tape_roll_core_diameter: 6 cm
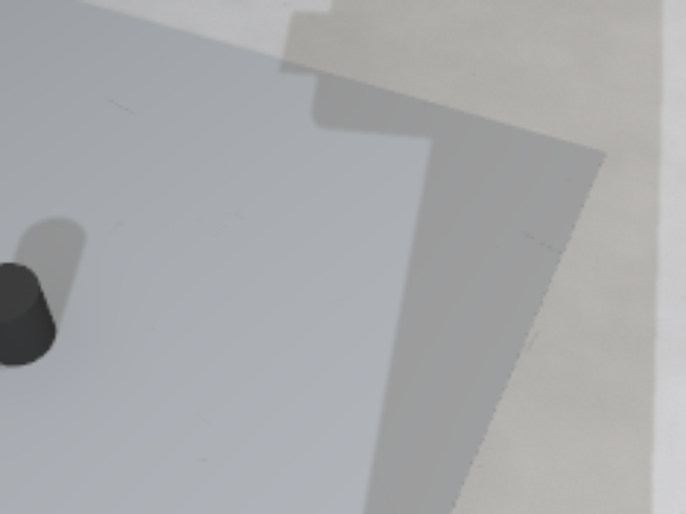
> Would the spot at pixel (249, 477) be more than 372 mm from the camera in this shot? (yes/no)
no
